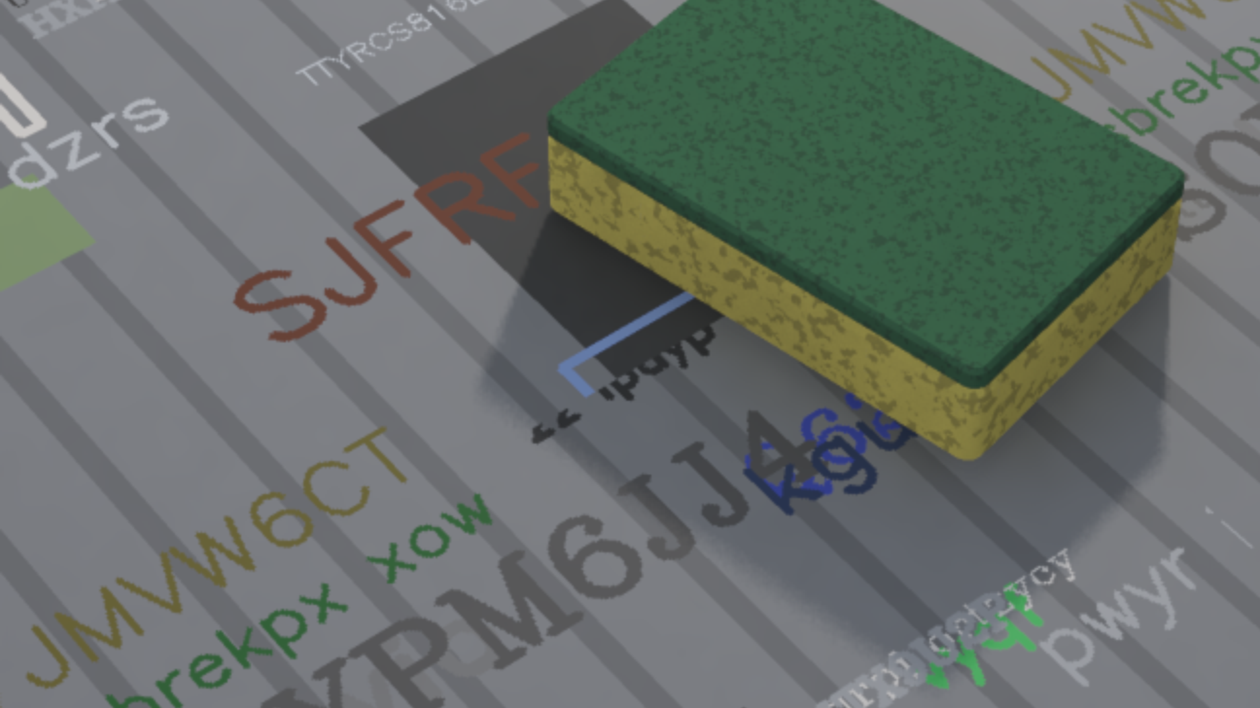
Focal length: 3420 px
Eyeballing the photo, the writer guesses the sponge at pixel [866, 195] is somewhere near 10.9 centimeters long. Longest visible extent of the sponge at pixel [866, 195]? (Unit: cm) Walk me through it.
Distance ≈ 69.5 cm
Edge pixels: (631, 45), (1102, 333)
Size in pixels = √((1102 − 631)² + (333 − 45)²) = 552 px
Physical size = distance × size in pixels / focal length = 69.5 × 552 / 3420 = 11.2 cm
